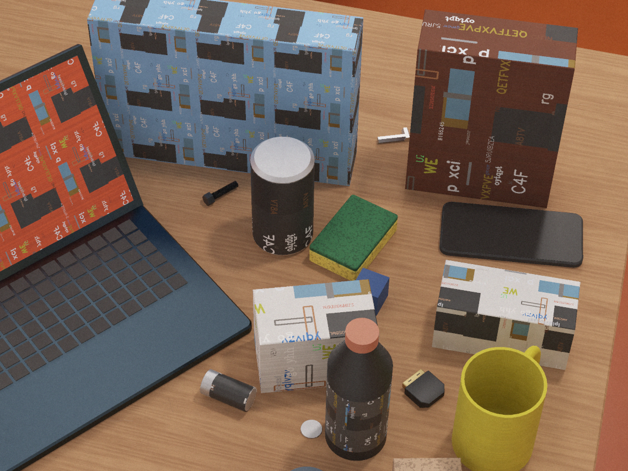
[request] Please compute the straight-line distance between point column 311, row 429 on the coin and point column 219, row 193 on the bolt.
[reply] The segment joining point column 311, row 429 on the coin and point column 219, row 193 on the bolt has a length of 1.1ft.
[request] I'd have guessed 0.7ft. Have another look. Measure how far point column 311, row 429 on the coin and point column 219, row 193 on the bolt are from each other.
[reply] A string stretched from point column 311, row 429 on the coin to point column 219, row 193 on the bolt would measure 1.1ft.
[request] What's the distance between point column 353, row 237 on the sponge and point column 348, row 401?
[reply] A string stretched from point column 353, row 237 on the sponge to point column 348, row 401 would measure 0.9ft.
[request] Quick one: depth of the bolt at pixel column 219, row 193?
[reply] The bolt at pixel column 219, row 193 has a depth from the camera of 5.3ft.
